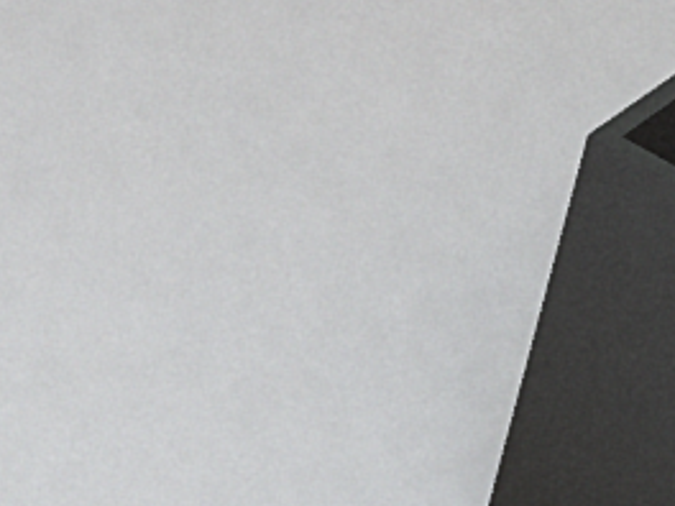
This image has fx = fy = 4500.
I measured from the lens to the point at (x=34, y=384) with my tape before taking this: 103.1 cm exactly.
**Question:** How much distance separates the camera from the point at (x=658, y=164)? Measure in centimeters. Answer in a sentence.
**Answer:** The depth is 93.4 cm.

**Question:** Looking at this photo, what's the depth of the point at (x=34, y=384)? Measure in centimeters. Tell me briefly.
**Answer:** 103.1 cm, as you mentioned.

